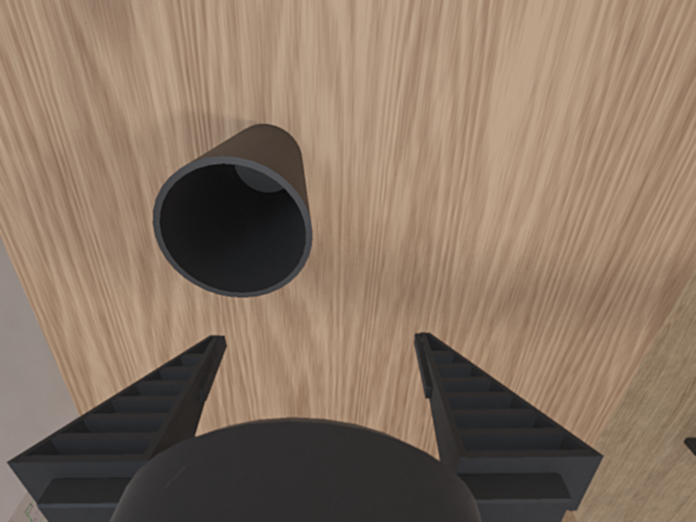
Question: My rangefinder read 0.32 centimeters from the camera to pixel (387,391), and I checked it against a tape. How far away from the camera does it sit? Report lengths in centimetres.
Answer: It looks closer to 40.2 centimeters, so I'd double-check that 0.32 centimeters.

